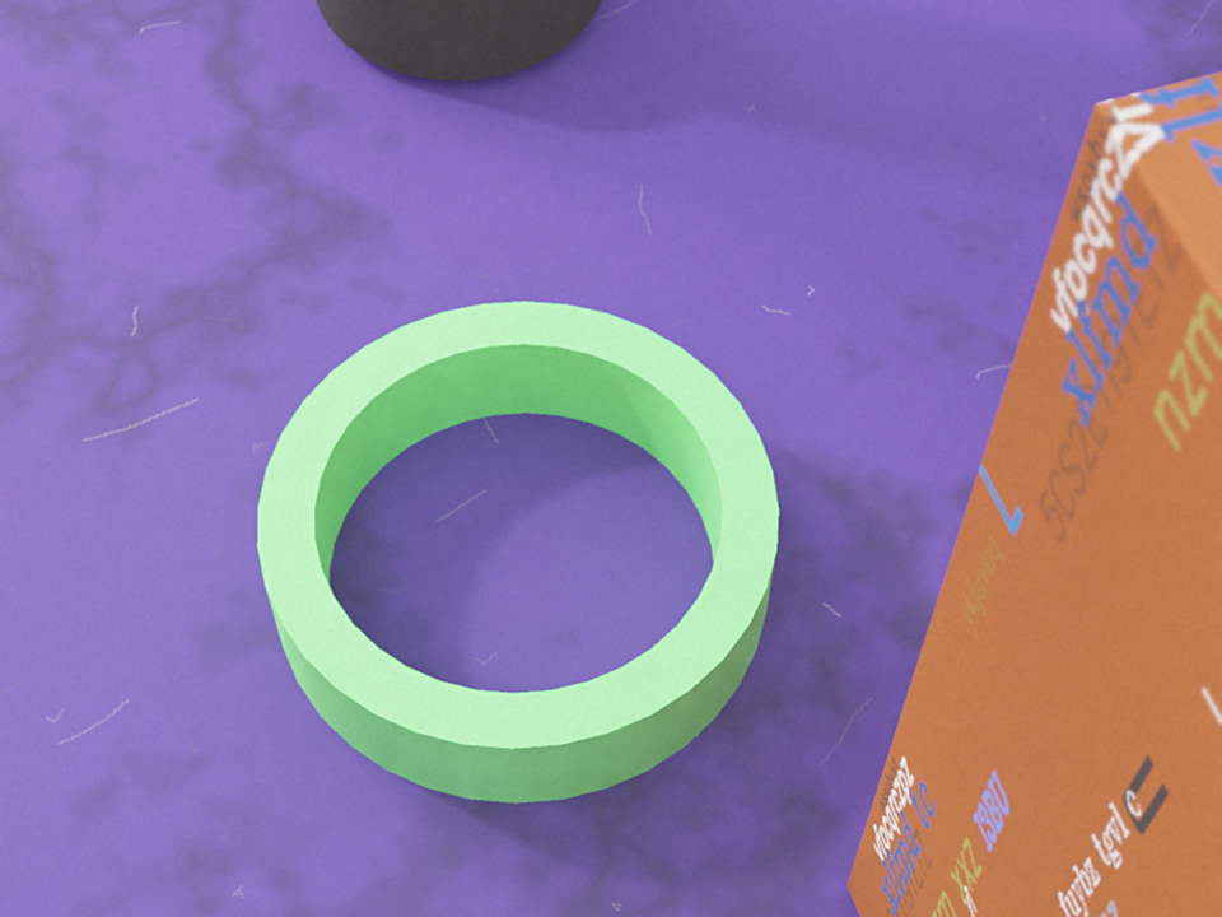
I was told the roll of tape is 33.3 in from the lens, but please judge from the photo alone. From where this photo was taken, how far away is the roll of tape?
15.3 in.
